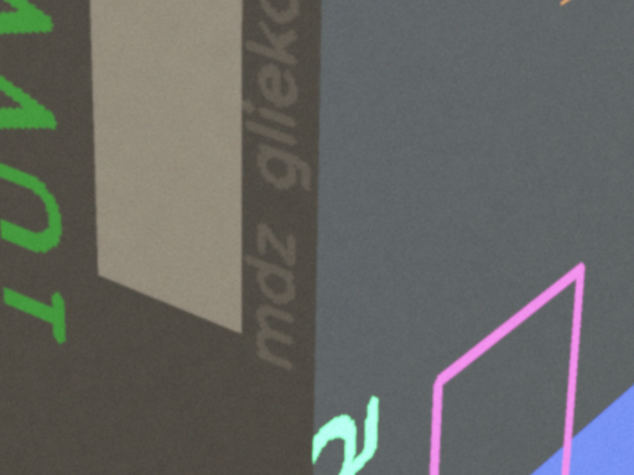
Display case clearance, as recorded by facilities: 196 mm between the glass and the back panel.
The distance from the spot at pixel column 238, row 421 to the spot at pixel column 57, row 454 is 32 mm.
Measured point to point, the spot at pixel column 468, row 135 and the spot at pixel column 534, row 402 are 51 mm apart.
